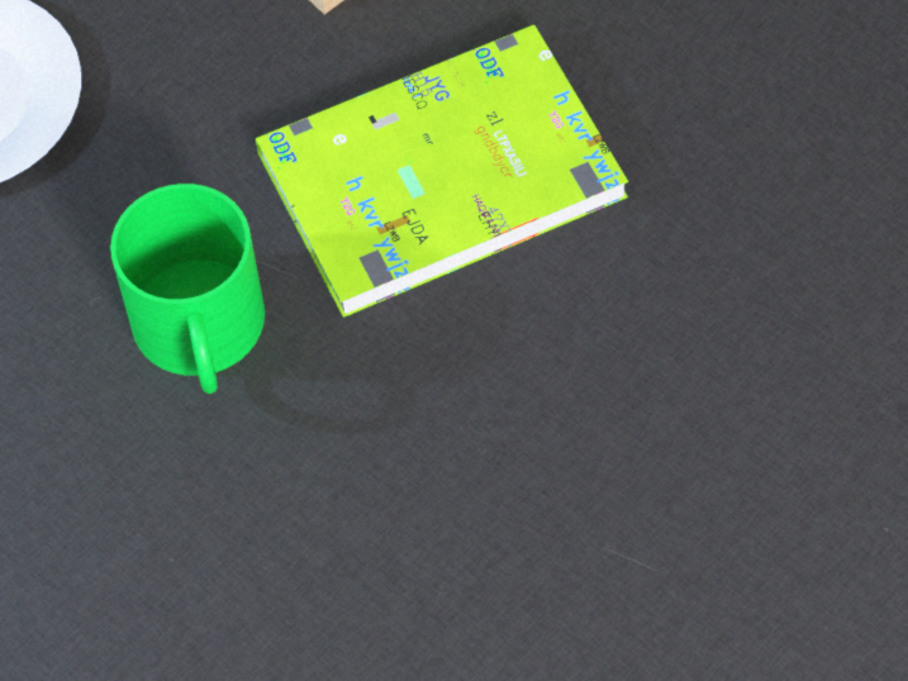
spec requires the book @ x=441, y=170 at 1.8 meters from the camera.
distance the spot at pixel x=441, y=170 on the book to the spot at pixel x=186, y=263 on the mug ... 0.18 meters
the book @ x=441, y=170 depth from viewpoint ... 1.89 meters
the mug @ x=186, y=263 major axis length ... 0.12 meters
